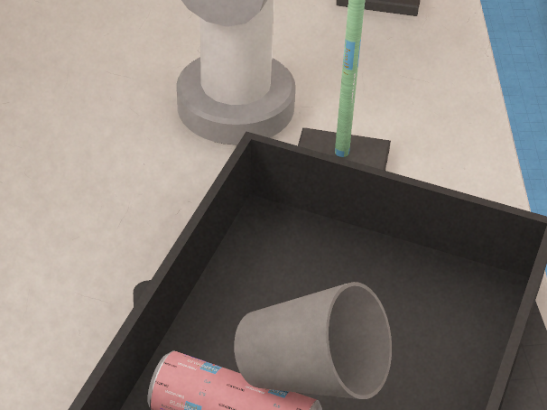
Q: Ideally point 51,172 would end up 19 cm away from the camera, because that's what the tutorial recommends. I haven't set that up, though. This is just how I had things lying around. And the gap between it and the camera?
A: ~118.2 cm
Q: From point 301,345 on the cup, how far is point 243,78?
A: ~40.8 cm
